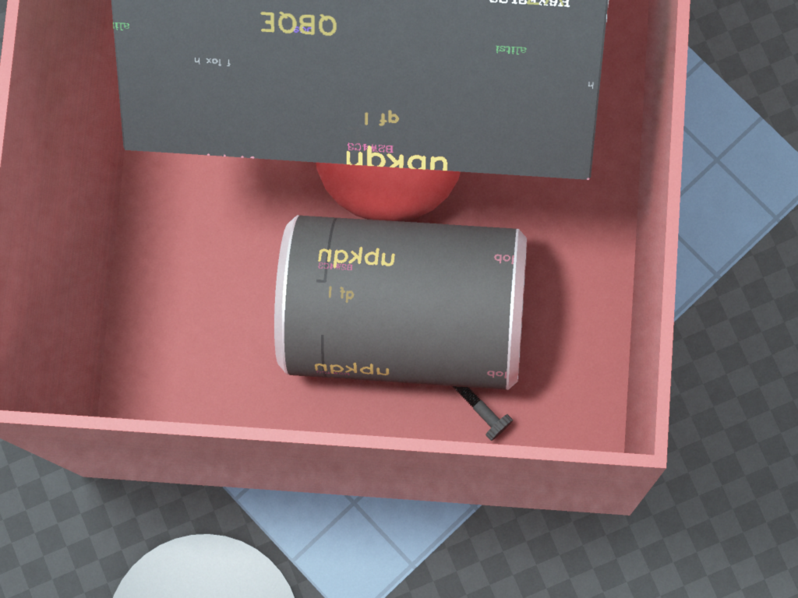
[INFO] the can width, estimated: 7 centimetres
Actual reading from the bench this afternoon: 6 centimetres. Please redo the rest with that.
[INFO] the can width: 6 centimetres
